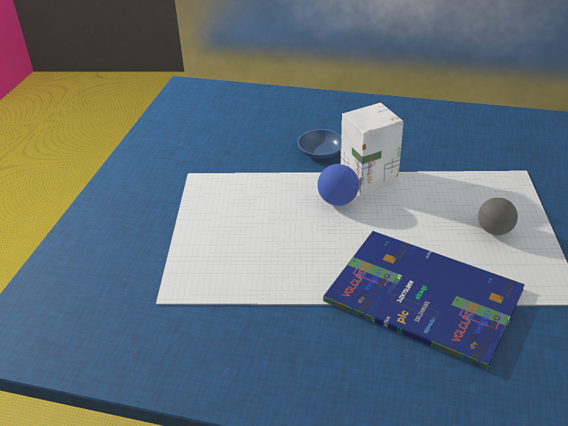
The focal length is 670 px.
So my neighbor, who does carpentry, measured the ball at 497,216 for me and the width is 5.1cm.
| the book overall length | 21.2cm |
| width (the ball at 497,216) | 5.1cm |
